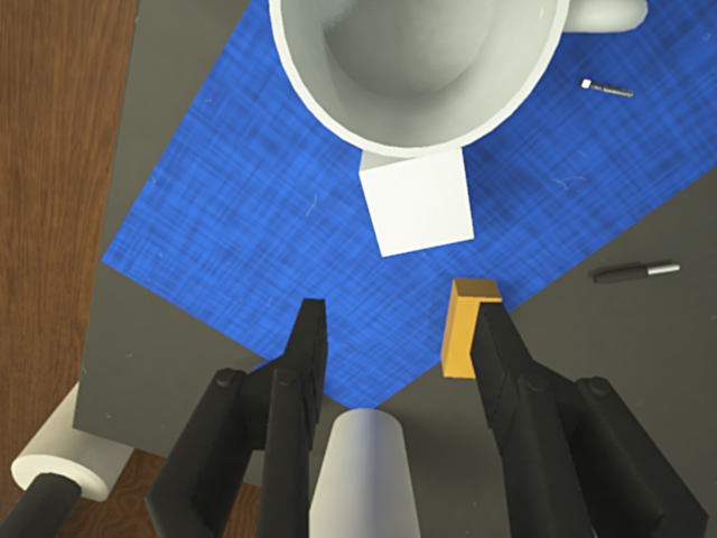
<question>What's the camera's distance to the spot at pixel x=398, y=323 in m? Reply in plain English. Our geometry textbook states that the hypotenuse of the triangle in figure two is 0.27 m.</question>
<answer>The distance from the camera to the spot at pixel x=398, y=323 is 0.289 m.</answer>
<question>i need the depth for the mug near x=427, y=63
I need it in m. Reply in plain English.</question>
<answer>The depth of the mug near x=427, y=63 is 0.196 m.</answer>
